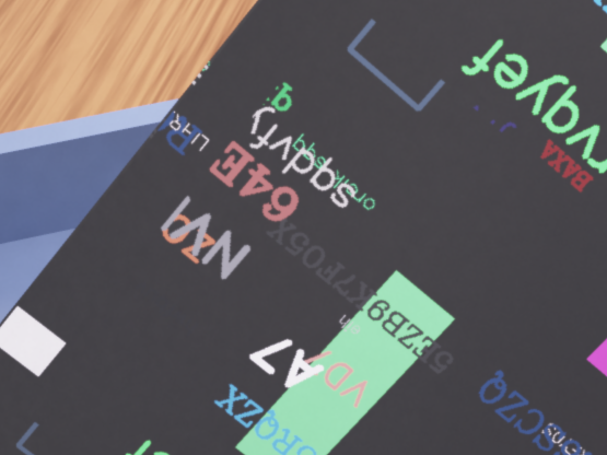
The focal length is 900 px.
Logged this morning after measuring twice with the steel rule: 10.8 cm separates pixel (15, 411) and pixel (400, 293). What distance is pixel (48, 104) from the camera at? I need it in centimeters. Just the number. 55
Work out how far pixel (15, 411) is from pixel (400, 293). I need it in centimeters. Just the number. 10.8
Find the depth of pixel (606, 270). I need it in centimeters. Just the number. 22.9
